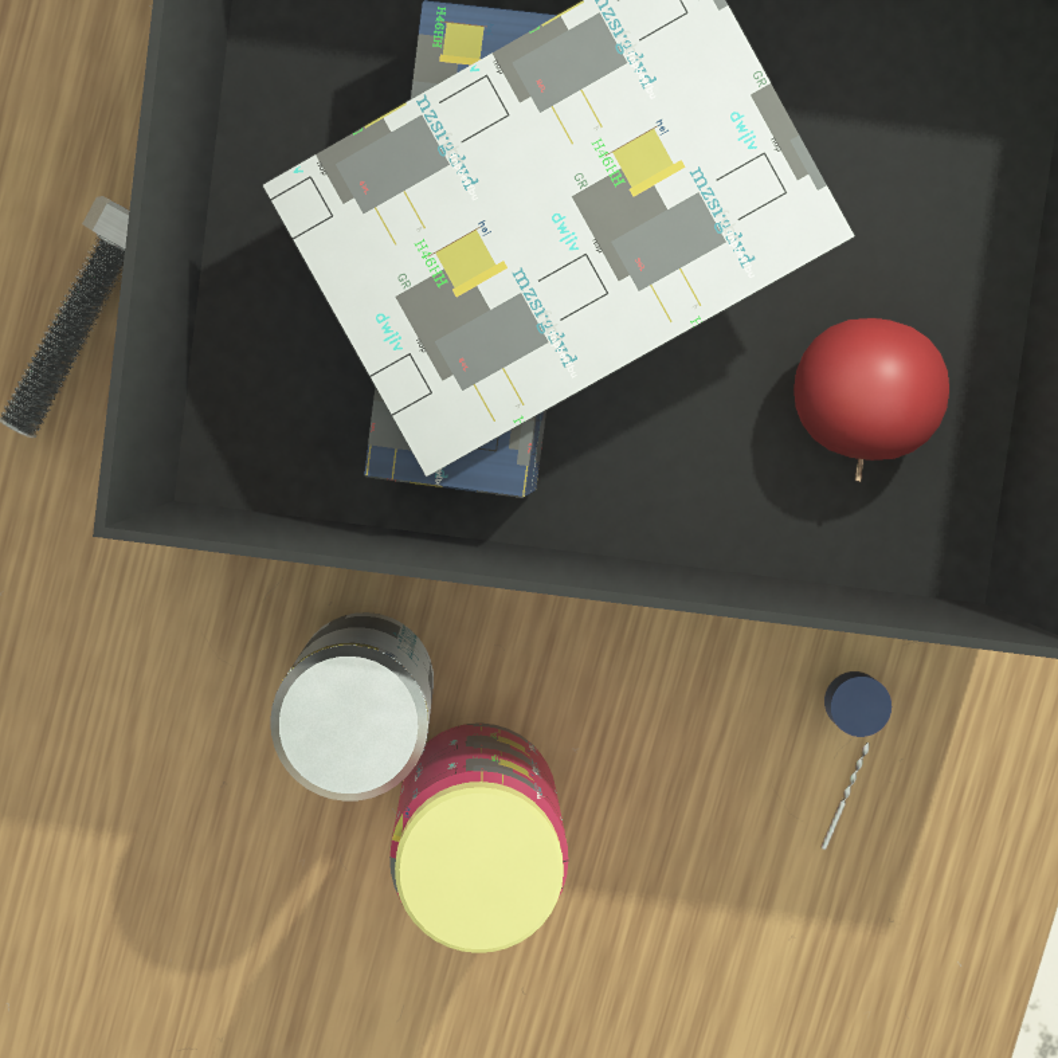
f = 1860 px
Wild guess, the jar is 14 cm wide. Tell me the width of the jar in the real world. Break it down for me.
Distance from the camera ~ 76.6 cm
Edge pixels: (392, 838), (565, 838)
Apparent size = 565 - 392 = 173 px
Physical size = distance from the camera * apparent size / focal length = 76.6 * 173 / 1860 = 7.1 cm
